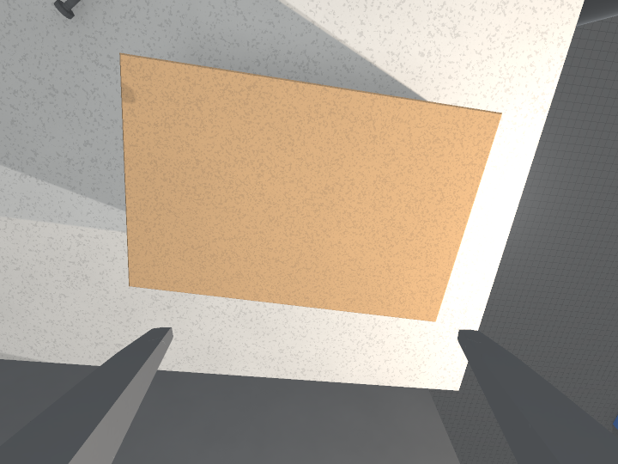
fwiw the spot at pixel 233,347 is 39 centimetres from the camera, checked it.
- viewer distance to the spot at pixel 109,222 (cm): 34
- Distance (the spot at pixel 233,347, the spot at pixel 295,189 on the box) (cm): 24
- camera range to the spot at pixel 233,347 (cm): 39
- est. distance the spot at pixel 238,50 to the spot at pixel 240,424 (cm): 42
